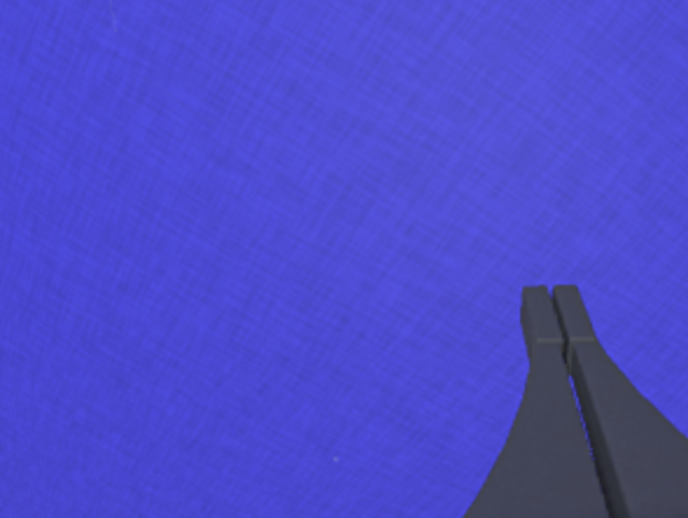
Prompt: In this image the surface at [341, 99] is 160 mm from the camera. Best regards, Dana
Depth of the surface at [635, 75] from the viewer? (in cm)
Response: 14.6 centimetres.

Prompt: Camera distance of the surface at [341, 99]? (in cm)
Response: 16 centimetres.

